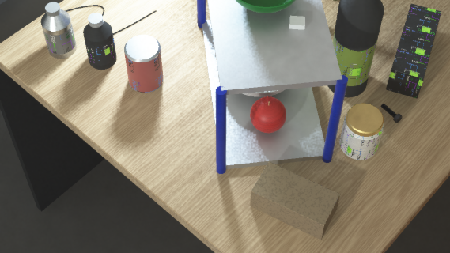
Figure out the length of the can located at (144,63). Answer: 0.12 m
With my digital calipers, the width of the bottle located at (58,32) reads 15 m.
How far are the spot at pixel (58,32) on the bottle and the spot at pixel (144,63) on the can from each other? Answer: 0.21 m
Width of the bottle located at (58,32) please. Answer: It looks closer to 0.06 m, so I'd double-check that 15 m.
